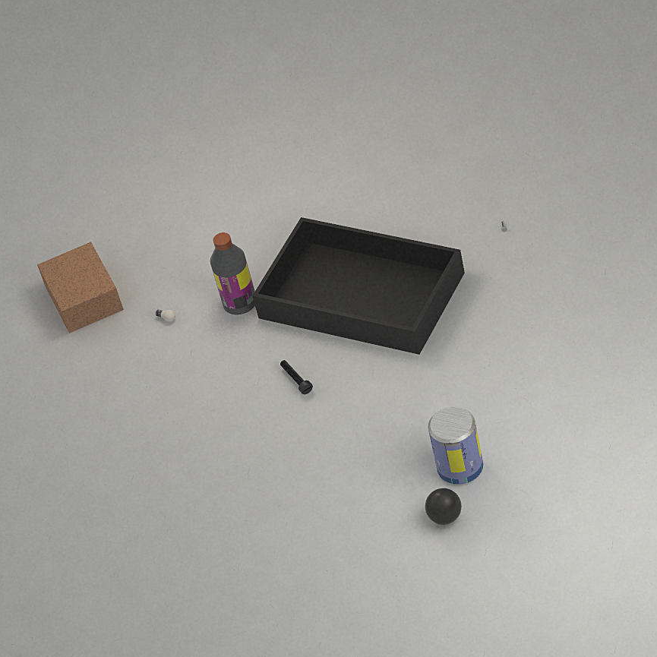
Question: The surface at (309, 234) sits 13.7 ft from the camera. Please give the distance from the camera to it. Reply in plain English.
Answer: It's 13.7 ft away.

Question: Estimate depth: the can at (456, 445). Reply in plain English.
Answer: The depth is 12.1 ft.

